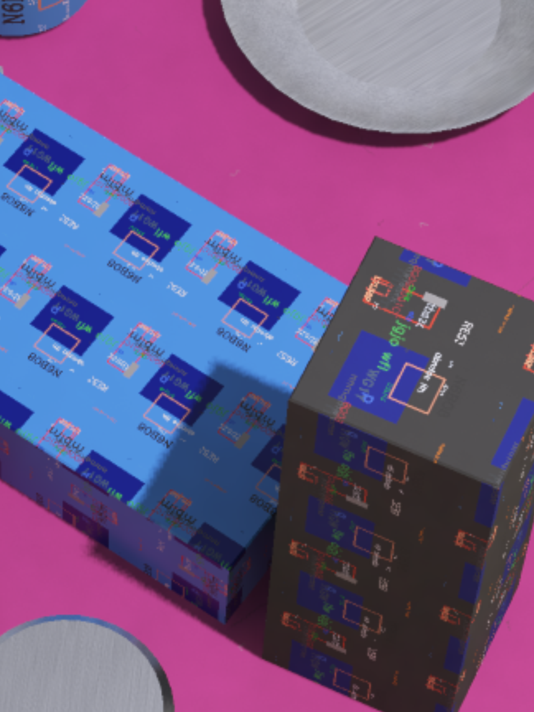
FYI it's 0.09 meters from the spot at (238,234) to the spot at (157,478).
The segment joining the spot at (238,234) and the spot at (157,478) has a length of 0.09 meters.
